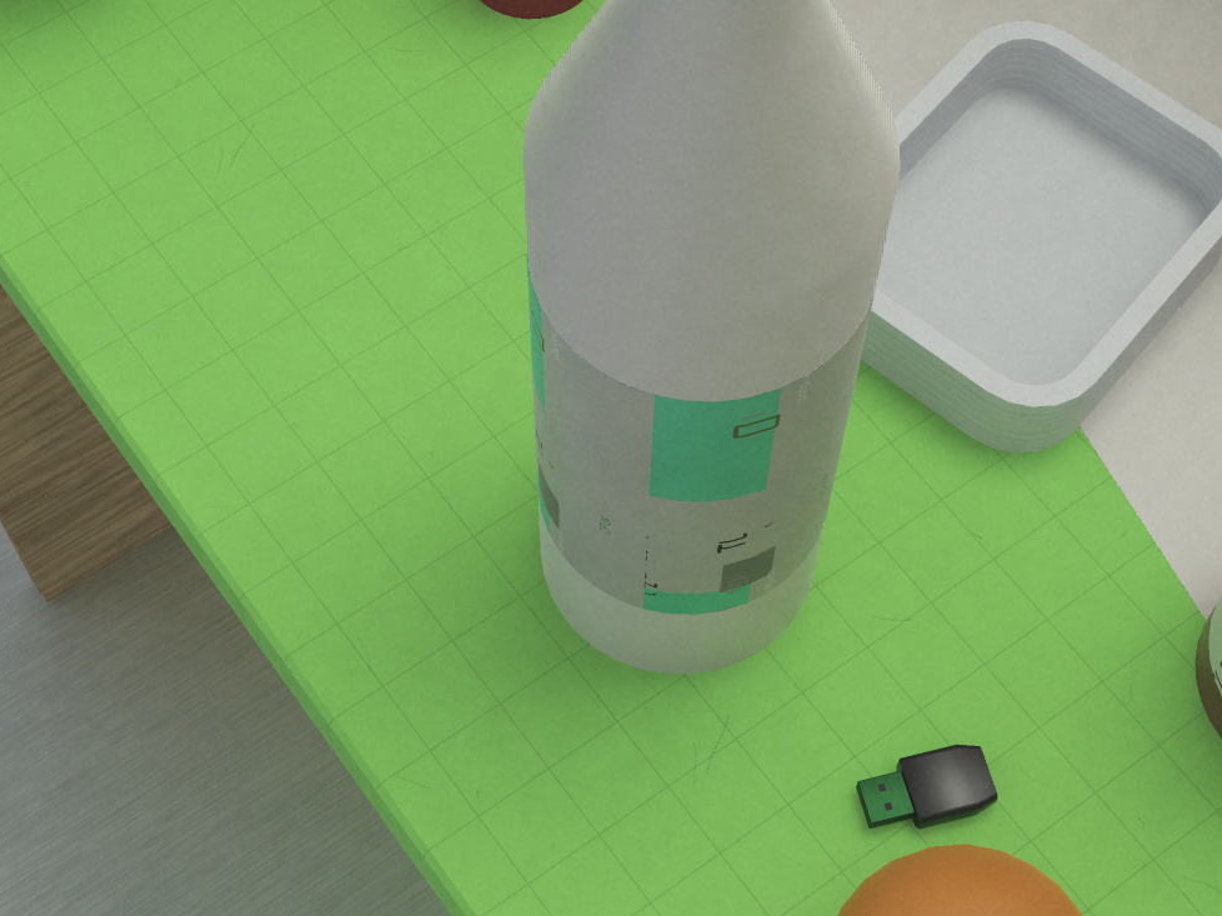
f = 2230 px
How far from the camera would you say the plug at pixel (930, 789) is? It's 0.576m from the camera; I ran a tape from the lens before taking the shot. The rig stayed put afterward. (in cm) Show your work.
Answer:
Distance from the camera = 57.6 cm (as stated)
There's nothing to calculate: the depth is 57.6 cm.
